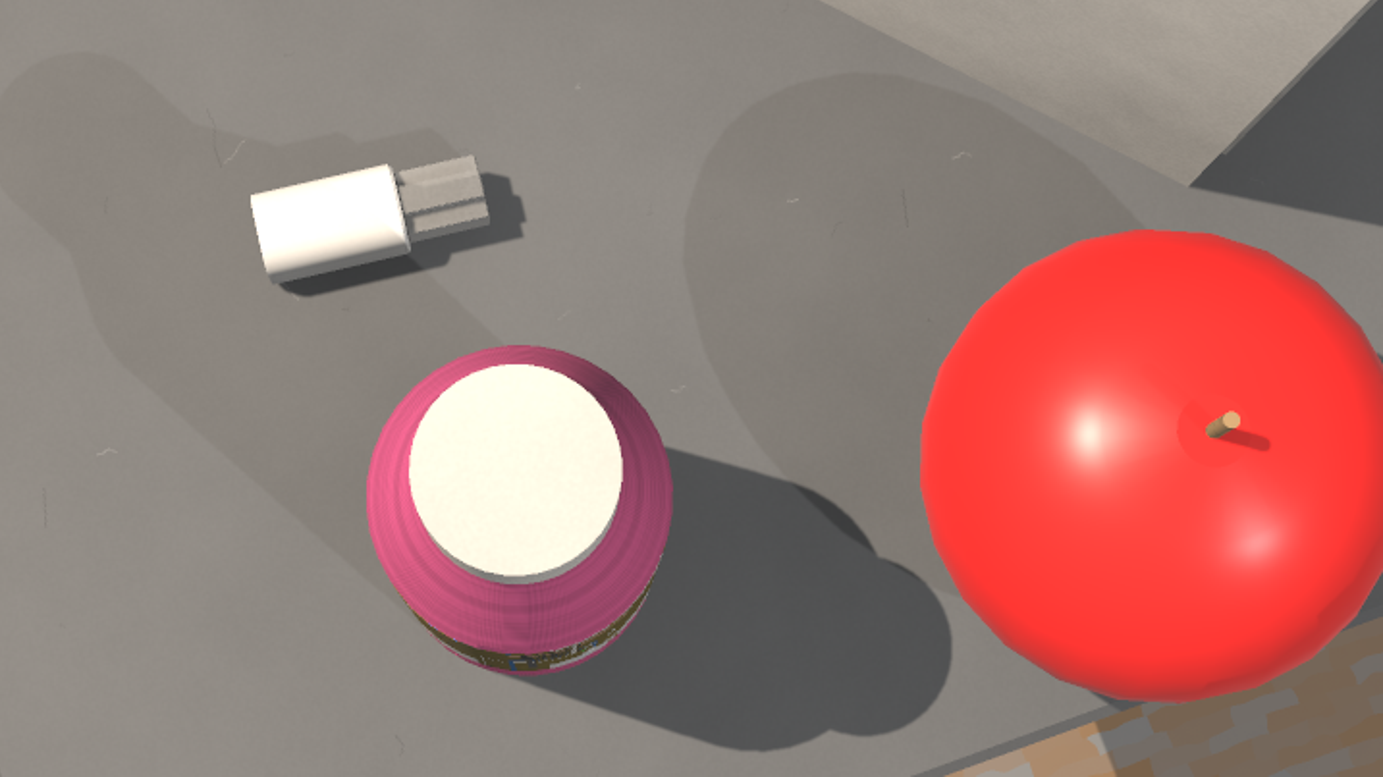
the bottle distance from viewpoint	349 mm.
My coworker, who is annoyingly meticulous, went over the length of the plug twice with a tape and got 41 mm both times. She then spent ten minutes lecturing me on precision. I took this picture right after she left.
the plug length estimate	41 mm.
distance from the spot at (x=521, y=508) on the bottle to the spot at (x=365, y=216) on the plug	107 mm.
